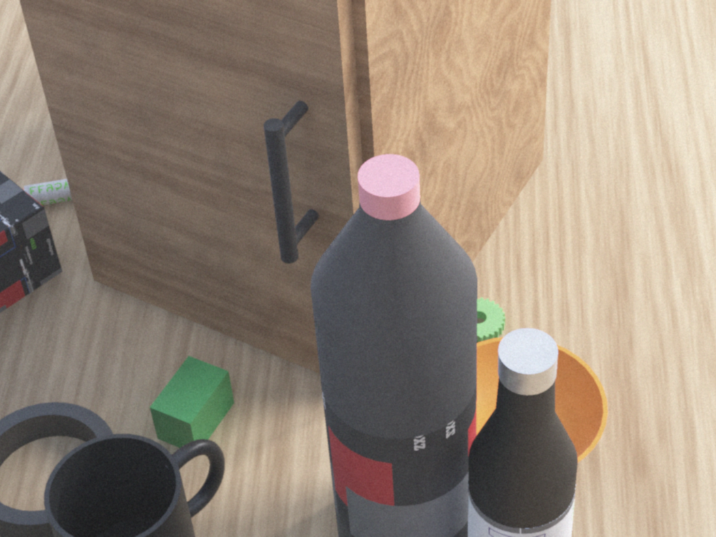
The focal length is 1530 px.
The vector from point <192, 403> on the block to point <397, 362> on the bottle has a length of 10 inches.
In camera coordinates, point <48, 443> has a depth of 41 inches.
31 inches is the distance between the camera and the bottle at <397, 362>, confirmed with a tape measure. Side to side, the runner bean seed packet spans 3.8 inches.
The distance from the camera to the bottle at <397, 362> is 31 inches.
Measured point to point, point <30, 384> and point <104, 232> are 5 inches apart.
